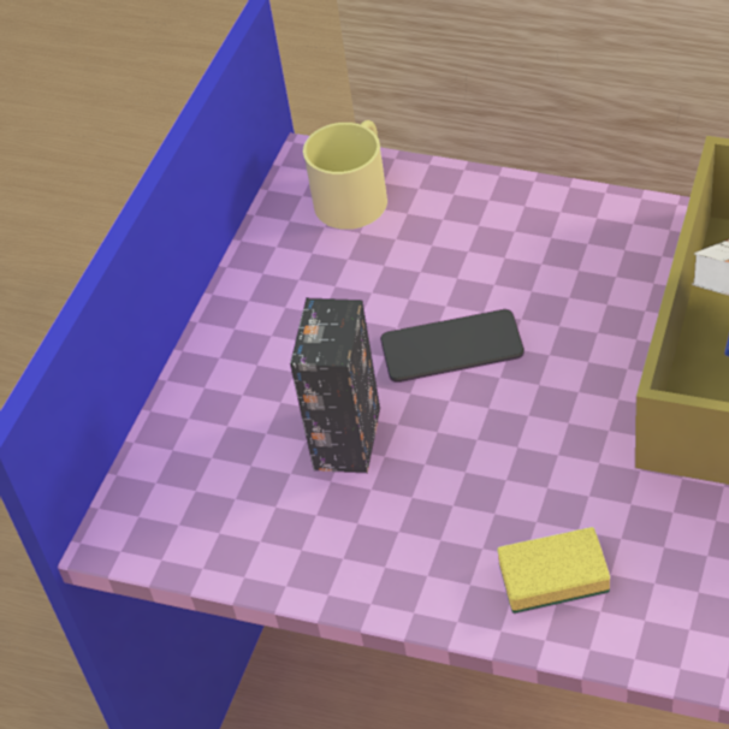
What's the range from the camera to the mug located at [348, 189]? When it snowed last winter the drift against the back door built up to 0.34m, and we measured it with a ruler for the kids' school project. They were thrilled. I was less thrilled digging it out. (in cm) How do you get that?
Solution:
Real size ≈ 12.6 cm
Endpoints: (336, 124), (356, 227)
Size in pixels = √((356 − 336)² + (227 − 124)²) = 105 px
Focal length ≈ 1680 px
Distance = focal length × real size ÷ size in pixels = 1680 × 12.6 ÷ 105 = 201.6 cm
